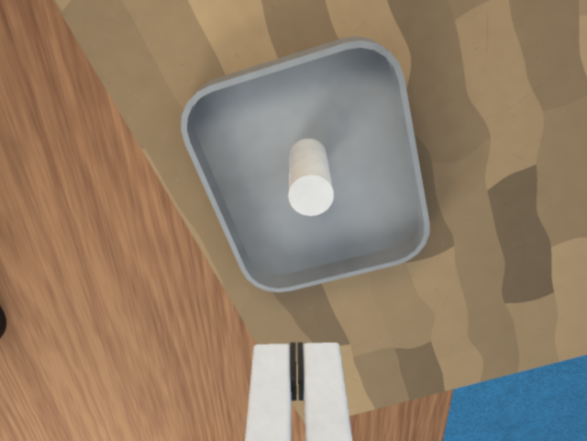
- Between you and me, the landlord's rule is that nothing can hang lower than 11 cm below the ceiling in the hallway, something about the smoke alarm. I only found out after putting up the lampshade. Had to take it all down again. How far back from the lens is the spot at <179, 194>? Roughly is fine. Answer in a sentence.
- The distance from the camera to the spot at <179, 194> is 38 cm.
